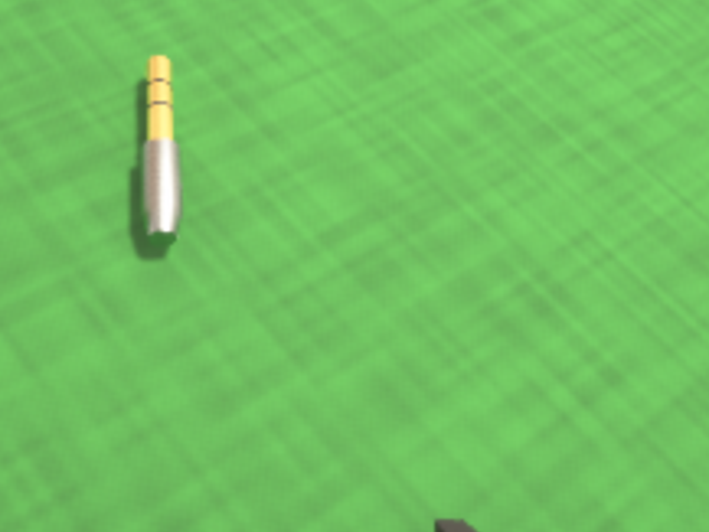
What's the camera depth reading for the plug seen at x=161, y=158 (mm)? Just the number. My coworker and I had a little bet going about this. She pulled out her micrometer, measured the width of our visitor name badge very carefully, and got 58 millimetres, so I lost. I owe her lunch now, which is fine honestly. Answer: 218
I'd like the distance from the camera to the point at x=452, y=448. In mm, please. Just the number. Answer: 206
